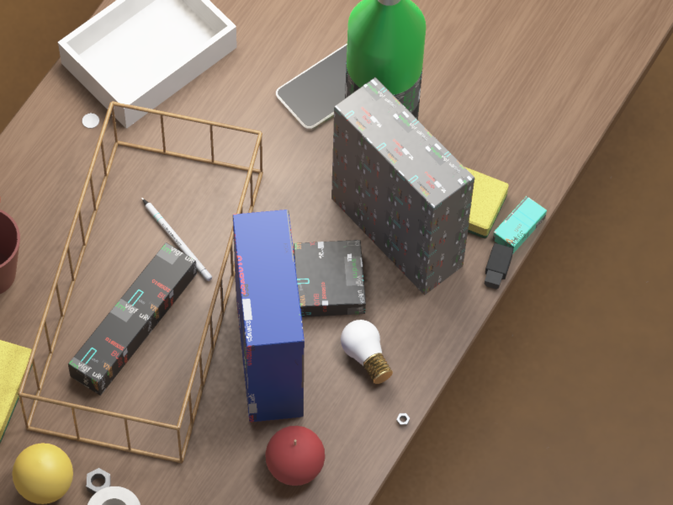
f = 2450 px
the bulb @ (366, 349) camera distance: 2.77m
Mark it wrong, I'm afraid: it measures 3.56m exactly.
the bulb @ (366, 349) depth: 3.56m
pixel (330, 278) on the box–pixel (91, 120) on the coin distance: 0.47m
